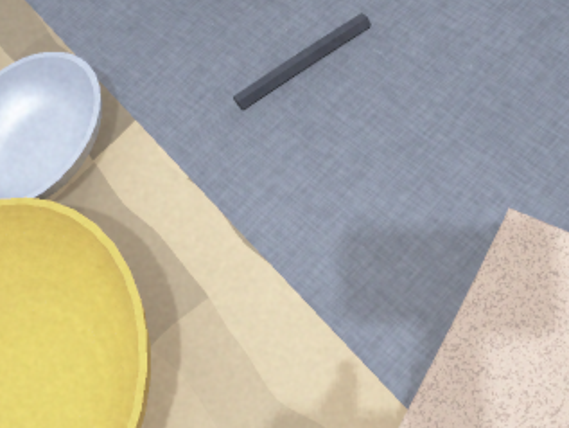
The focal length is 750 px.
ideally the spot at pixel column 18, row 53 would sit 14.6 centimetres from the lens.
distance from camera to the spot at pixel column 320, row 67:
32.9 centimetres
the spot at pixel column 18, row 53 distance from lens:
38.8 centimetres
